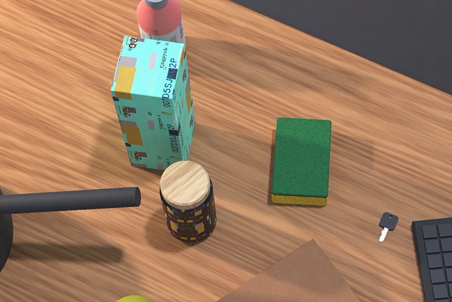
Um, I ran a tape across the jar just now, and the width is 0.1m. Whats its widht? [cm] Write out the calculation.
Physical size ~ 10.0 cm (from the question)
Answer: 10.0 cm
